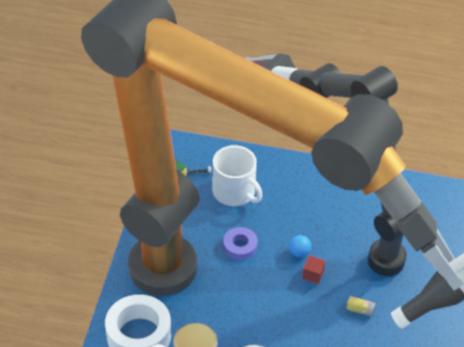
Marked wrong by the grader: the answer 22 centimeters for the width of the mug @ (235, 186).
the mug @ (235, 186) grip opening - 9 centimeters
